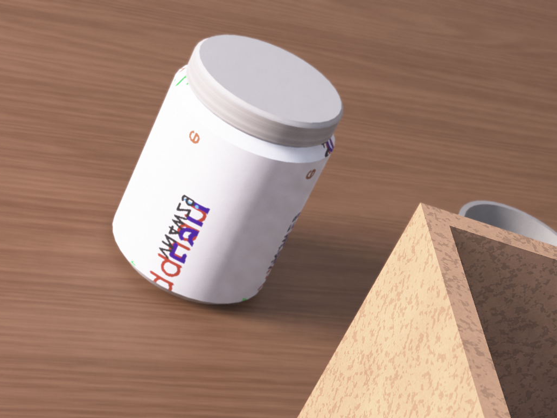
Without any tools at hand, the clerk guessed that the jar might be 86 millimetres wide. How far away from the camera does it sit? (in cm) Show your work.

Physical size ≈ 8.5 cm
Opposite edges: (150, 133), (302, 209)
Size in pixels = √((302 − 150)² + (209 − 133)²) = 170 px
Focal length ≈ 1390 px
Depth = focal length × physical size ÷ size in pixels = 1390 × 8.5 ÷ 170 = 69.5 cm
